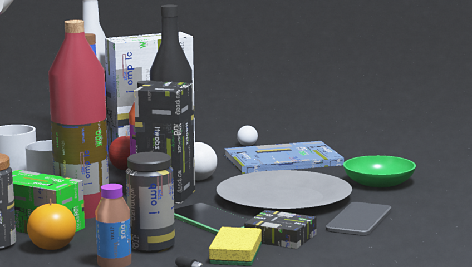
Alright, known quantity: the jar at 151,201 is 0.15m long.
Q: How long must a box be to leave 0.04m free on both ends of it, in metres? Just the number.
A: 0.23
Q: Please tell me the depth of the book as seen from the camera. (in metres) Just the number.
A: 2.32
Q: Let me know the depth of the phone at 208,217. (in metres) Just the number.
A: 1.99
